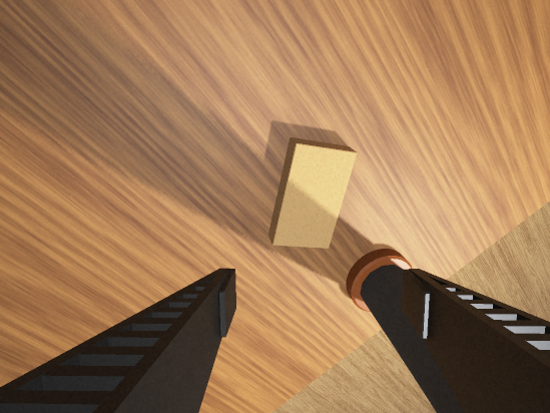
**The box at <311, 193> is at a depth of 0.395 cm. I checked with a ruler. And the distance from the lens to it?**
Roughly 0.395 metres. The 0.395 cm figure must have the wrong number or unit.

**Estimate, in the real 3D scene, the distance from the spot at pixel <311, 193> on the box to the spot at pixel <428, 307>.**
about 0.272 metres

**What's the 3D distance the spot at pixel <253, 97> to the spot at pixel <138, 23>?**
about 0.115 metres

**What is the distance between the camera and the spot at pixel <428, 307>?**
about 0.128 metres

